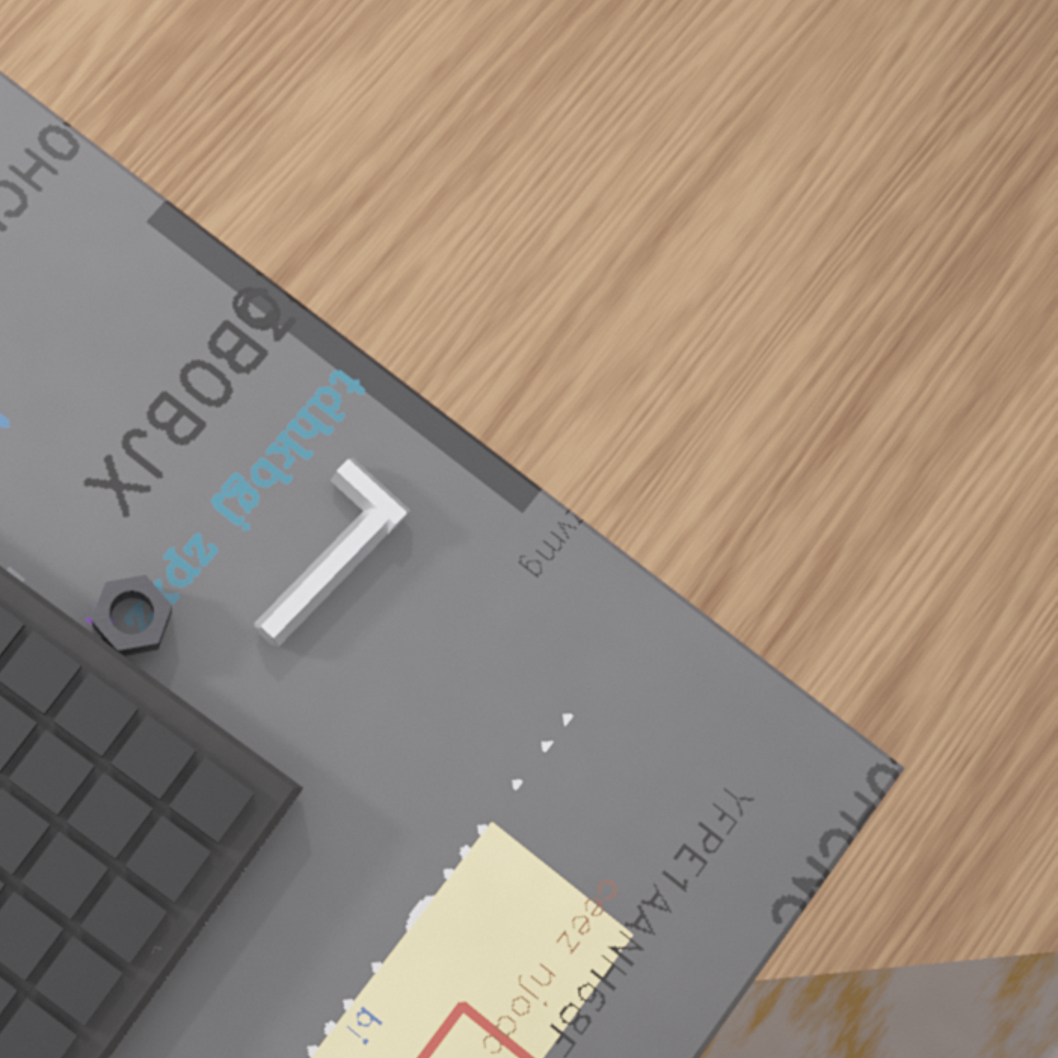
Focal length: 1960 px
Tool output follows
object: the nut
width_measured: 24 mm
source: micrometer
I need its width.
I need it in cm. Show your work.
Real size ≈ 2.4 cm (your figure)
So the width is 2.4 cm.
